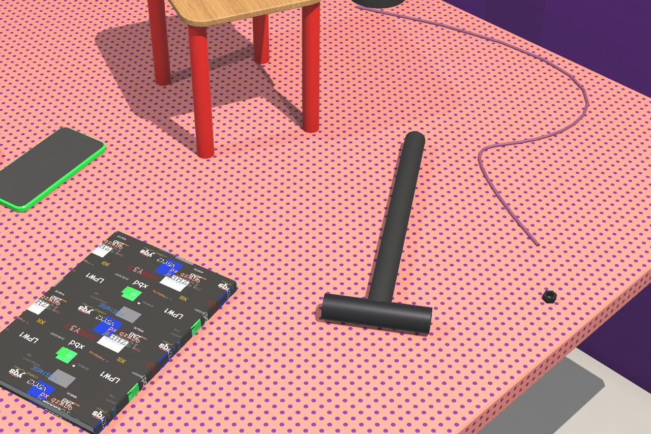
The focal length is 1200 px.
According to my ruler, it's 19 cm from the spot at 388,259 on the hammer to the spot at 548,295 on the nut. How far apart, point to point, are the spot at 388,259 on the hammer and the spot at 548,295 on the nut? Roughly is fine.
19 cm
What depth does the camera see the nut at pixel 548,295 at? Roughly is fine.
140 cm
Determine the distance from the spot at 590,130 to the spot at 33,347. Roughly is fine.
81 cm
